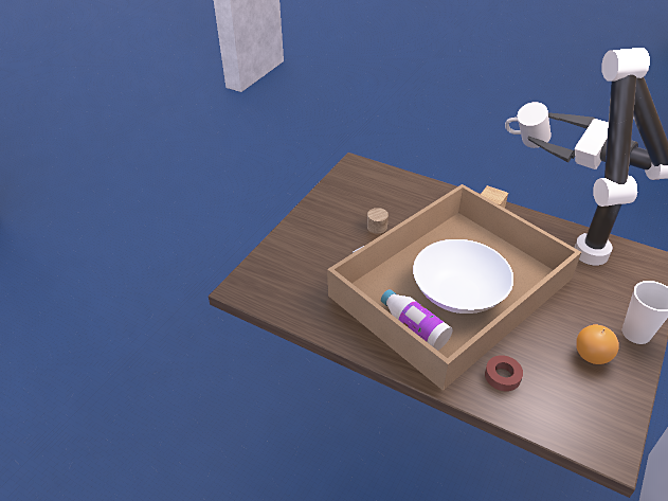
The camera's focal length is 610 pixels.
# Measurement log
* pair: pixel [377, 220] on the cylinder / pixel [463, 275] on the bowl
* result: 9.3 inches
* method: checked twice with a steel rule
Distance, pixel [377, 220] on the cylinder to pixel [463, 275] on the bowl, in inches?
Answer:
9.3 inches
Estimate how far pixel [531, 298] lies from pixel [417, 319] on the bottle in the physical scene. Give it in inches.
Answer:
About 9.2 inches
